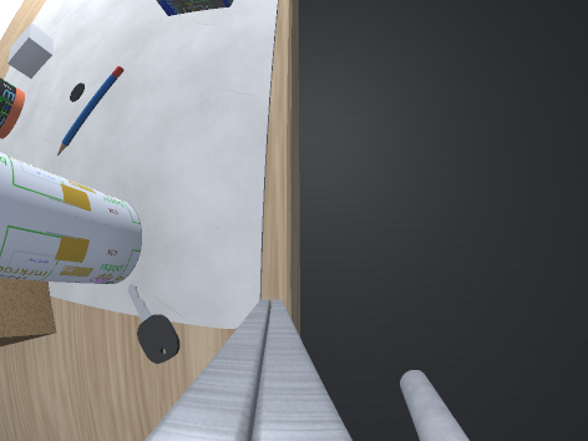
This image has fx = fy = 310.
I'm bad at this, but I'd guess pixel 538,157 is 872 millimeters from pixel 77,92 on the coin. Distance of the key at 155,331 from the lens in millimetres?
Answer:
153
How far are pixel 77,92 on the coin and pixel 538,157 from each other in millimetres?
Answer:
1299
